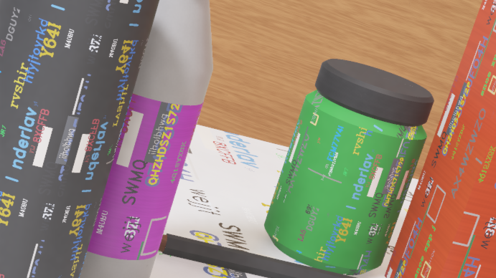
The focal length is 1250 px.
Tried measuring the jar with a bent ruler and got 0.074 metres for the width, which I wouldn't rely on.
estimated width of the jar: 0.061 metres
